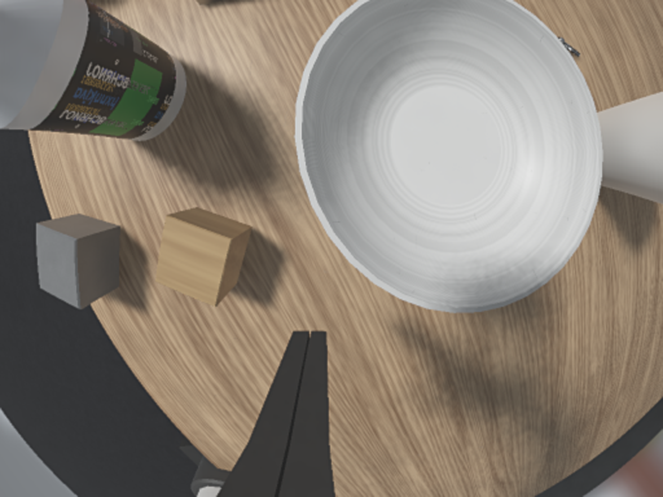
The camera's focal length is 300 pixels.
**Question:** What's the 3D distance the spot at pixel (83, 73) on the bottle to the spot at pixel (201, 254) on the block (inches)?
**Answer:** 4.3

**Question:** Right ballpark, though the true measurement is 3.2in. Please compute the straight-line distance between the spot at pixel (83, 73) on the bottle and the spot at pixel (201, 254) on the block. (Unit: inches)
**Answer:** 3.2

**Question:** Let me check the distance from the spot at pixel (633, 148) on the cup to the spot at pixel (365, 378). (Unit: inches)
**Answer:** 7.2

